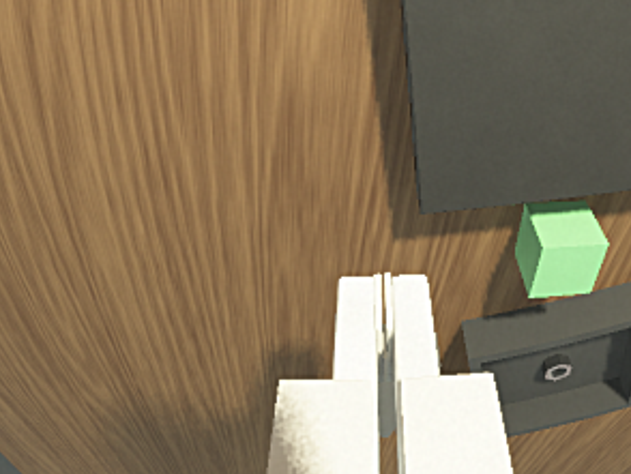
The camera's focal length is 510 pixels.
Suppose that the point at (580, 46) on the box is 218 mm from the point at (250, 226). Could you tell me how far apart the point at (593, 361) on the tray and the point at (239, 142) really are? About 351 mm
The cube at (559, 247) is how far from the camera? About 262 mm
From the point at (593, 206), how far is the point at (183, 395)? About 395 mm
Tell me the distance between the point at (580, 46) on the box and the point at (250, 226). 218 mm
